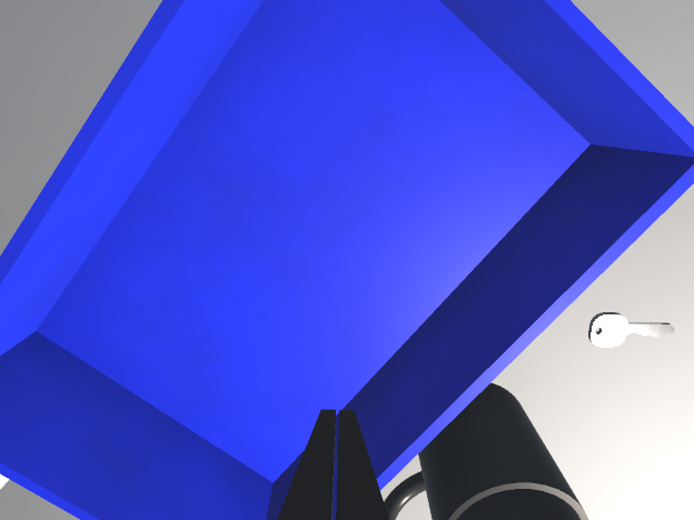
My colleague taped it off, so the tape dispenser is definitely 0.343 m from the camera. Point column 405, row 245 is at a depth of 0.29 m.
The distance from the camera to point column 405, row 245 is 0.29 m.
